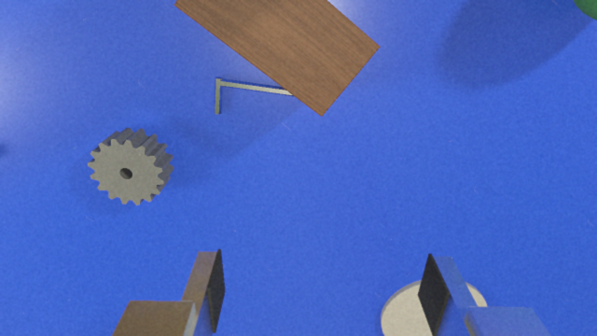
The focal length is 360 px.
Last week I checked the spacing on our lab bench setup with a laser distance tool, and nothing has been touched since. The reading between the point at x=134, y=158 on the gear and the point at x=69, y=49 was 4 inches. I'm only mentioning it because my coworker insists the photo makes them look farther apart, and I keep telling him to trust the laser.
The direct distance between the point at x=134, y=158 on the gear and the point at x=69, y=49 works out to 4 inches.
